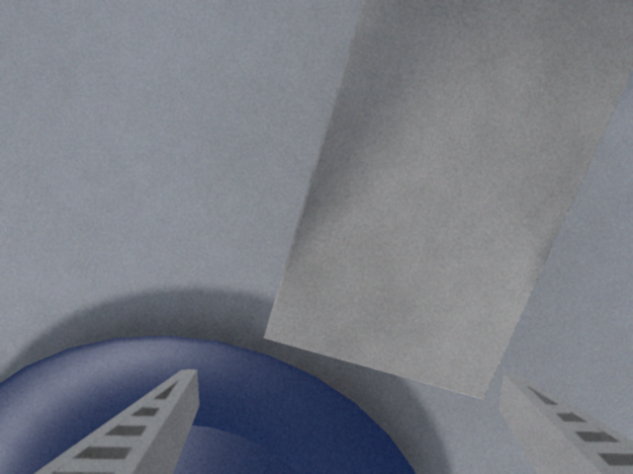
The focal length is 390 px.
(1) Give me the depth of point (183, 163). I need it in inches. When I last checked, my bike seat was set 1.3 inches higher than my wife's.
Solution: 6.6 inches
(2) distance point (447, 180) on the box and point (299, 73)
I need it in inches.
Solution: 3.2 inches
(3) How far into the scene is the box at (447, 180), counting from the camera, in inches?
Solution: 4.5 inches
